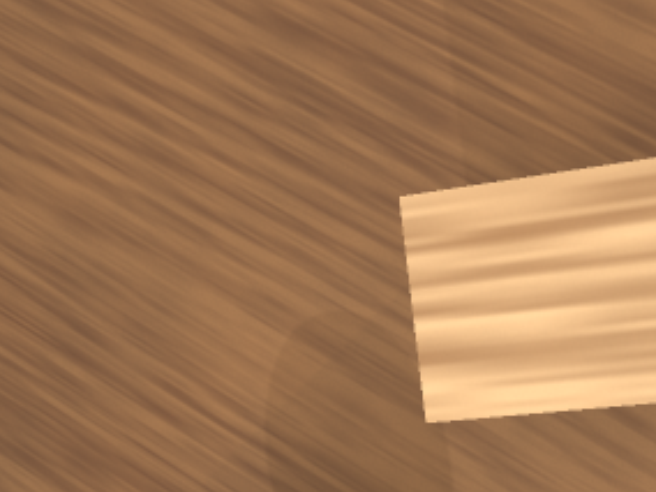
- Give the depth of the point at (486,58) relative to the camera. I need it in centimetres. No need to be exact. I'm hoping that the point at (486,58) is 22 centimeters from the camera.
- 27 centimeters
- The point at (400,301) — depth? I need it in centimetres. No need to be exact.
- 28 centimeters
